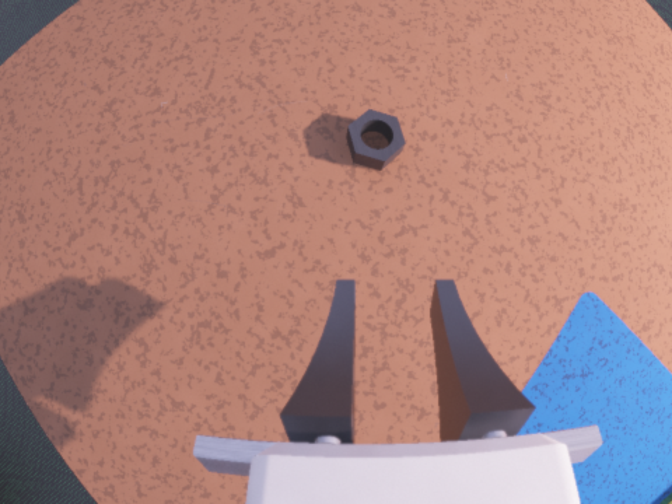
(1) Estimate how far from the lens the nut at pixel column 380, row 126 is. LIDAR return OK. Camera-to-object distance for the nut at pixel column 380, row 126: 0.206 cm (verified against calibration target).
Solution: 0.206 cm can't be right. It looks like about 0.206 meters.
